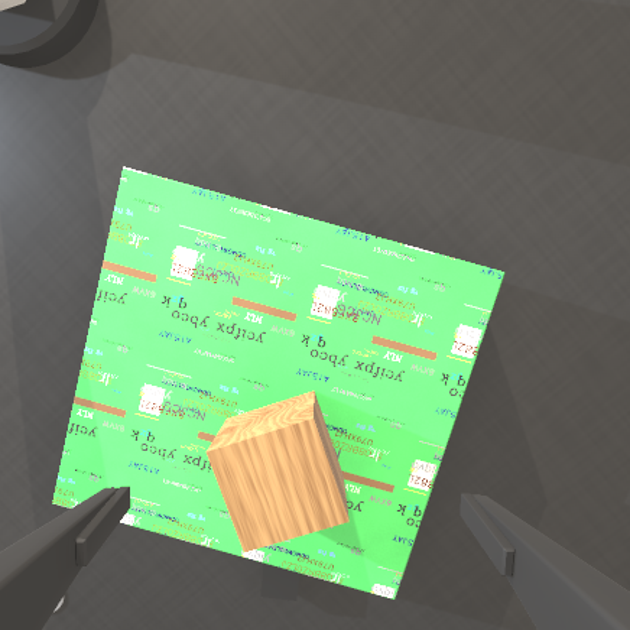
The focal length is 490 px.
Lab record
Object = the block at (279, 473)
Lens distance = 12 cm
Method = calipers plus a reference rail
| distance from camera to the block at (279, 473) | 12 cm |
